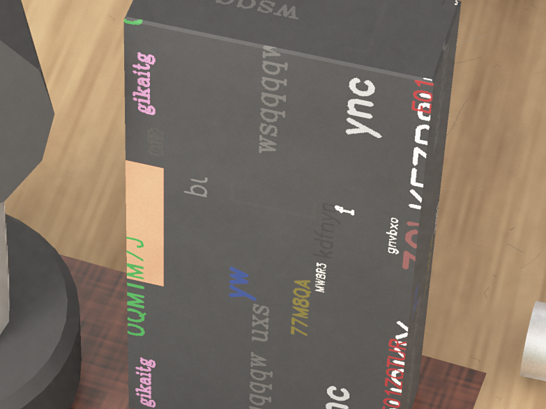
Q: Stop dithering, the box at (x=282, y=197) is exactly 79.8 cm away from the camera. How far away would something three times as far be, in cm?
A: 239.4 cm.
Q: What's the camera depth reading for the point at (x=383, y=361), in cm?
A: ~83.9 cm.
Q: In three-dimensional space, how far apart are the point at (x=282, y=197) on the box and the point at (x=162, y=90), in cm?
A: ~5.2 cm.
